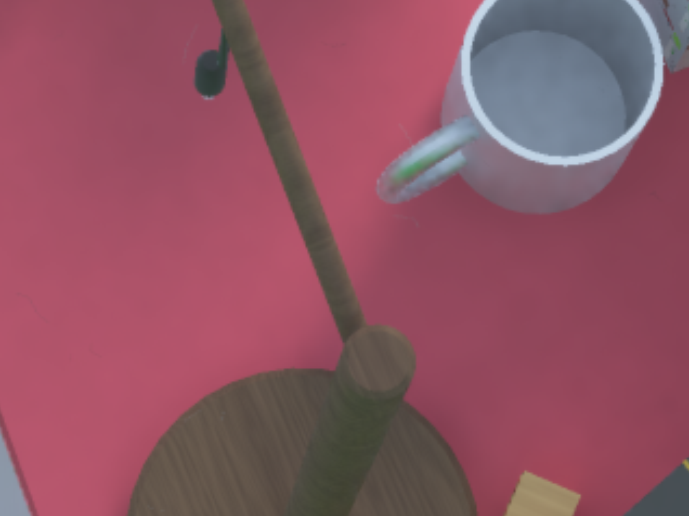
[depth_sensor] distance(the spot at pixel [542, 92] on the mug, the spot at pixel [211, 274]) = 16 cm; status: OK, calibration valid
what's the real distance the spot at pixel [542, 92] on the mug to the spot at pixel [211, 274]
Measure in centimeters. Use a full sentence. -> A string stretched from the spot at pixel [542, 92] on the mug to the spot at pixel [211, 274] would measure 16 cm.
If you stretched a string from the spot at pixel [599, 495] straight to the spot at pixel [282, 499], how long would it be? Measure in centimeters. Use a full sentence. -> As the crow flies, the spot at pixel [599, 495] to the spot at pixel [282, 499] is 13 cm.
